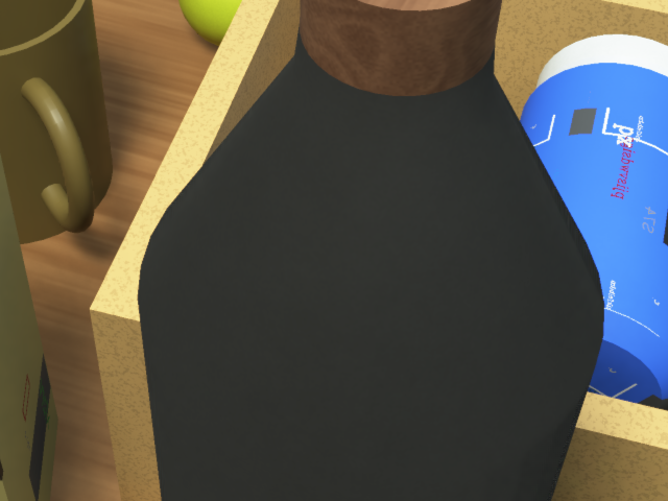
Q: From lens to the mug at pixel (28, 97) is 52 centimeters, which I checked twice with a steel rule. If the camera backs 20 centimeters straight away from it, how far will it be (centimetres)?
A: 72 centimeters
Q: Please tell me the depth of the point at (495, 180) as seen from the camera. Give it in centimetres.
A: 22 centimeters
